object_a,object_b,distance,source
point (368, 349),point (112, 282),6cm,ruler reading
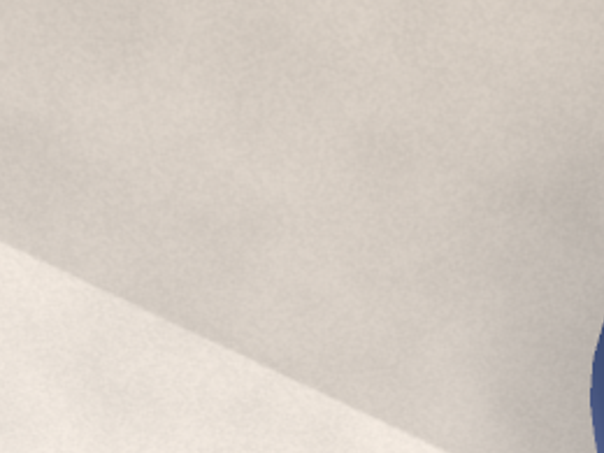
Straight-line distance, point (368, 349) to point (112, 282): 6cm.
